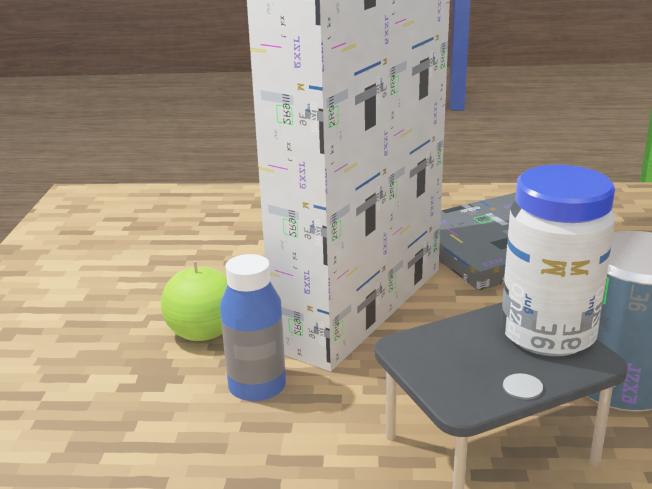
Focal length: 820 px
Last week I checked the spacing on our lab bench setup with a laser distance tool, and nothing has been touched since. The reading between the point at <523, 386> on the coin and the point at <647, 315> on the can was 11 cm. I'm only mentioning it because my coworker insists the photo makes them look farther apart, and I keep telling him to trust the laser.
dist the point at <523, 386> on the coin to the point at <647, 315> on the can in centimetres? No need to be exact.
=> 11
